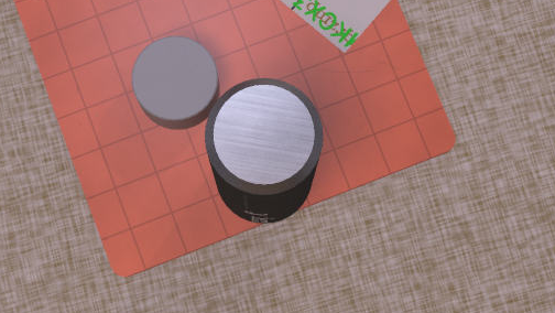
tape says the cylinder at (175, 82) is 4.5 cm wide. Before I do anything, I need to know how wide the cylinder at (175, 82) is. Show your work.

True size = 4.5 cm (given)
So the width is 4.5 cm.
